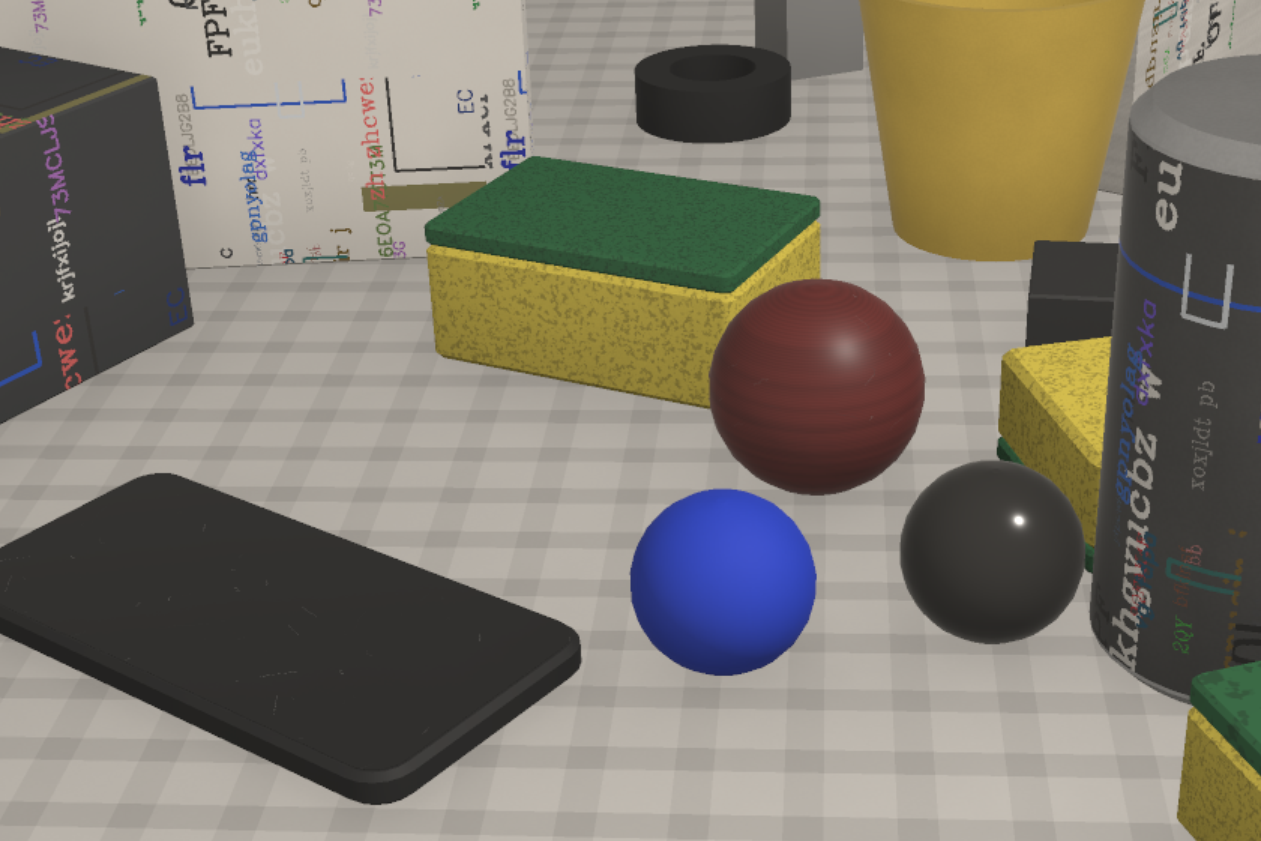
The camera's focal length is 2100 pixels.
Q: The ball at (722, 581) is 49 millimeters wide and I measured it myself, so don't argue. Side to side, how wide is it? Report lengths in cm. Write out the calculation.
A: True span ≈ 4.9 cm (as stated)
No estimate is needed, so the answer is 4.9 cm.
